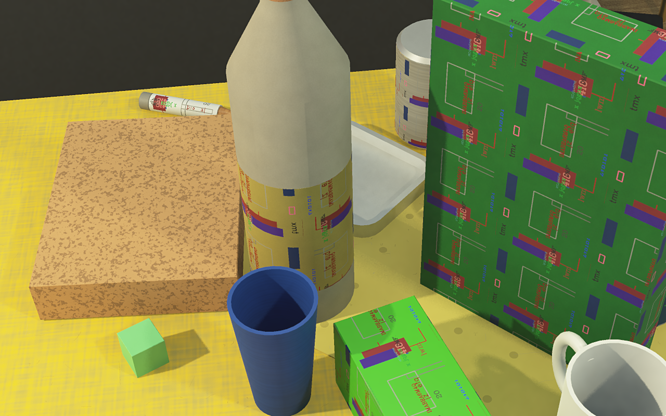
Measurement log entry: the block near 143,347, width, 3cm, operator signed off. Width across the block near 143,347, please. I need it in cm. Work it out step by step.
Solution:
Real size = 3.0 cm, as given
Answer: 3.0 cm
